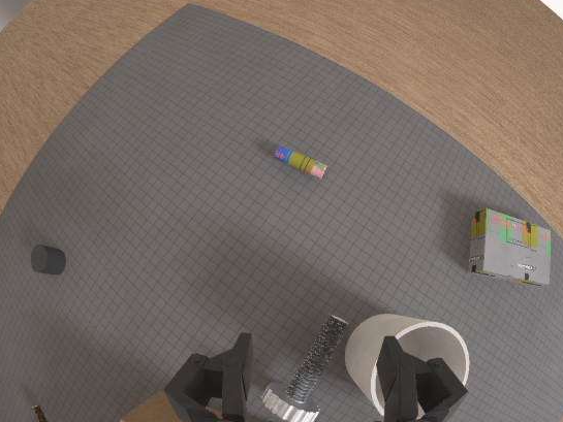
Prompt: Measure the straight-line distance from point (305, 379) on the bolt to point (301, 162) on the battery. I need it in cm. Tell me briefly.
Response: Around 18.9cm.

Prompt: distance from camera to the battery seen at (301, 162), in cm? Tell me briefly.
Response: 26.6cm.

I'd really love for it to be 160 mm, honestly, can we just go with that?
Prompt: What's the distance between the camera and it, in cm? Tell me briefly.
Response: Depth: 26.6cm.

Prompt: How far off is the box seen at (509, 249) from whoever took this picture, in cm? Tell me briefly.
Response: Around 22.6cm.

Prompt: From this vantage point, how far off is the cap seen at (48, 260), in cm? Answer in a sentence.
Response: That's 22.6cm.

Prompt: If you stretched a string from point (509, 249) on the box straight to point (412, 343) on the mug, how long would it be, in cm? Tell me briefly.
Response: About 14cm.

